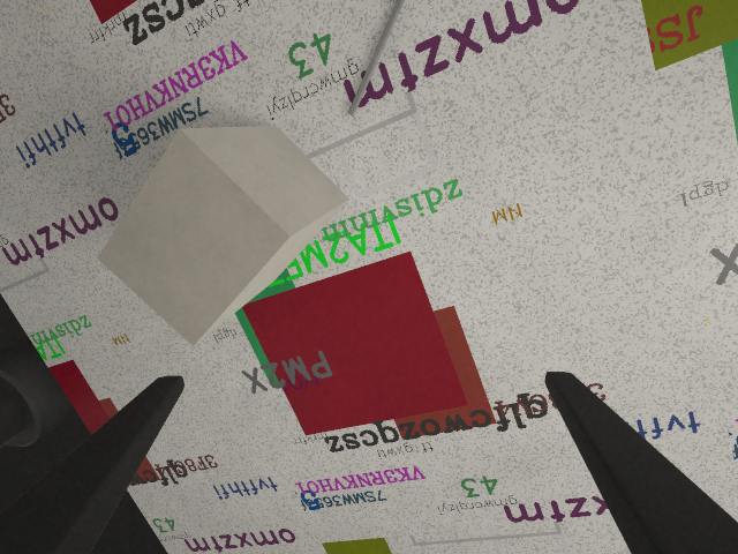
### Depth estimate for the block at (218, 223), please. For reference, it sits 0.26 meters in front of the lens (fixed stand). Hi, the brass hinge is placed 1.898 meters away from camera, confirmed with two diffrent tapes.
0.26 meters.

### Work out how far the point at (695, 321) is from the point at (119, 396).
0.602 meters.

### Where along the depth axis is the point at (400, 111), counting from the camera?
0.337 meters.

